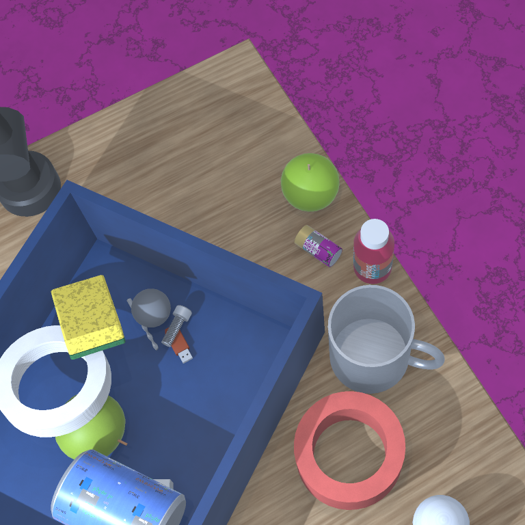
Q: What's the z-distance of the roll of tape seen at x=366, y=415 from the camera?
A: around 99.1 centimeters
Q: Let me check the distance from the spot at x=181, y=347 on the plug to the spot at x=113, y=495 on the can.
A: around 20 centimeters
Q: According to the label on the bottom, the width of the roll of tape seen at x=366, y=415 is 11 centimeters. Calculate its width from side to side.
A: 11 centimeters
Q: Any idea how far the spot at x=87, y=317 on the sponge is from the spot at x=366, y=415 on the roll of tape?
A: around 29.4 centimeters
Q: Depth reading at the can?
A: around 88.3 centimeters
